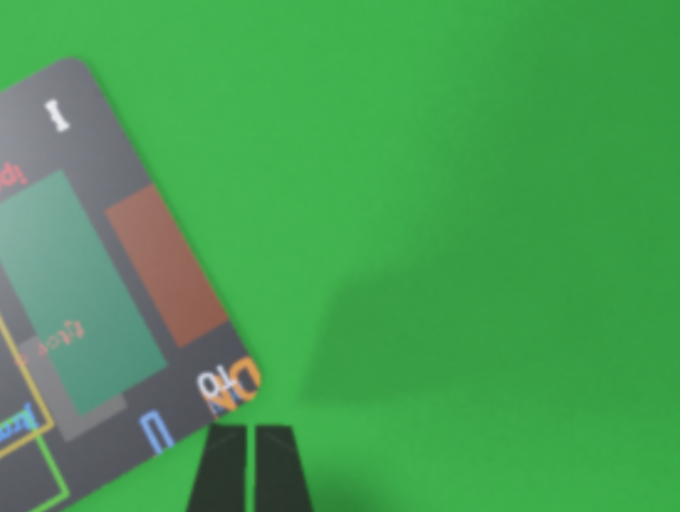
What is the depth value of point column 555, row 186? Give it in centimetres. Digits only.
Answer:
15.9
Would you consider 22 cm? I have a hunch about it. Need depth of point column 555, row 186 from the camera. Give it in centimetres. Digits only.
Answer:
15.9
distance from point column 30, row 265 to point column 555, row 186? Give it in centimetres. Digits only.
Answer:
7.1
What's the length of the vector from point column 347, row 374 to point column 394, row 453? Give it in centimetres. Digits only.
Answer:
1.1
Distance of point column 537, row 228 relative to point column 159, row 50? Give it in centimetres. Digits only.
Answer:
5.7
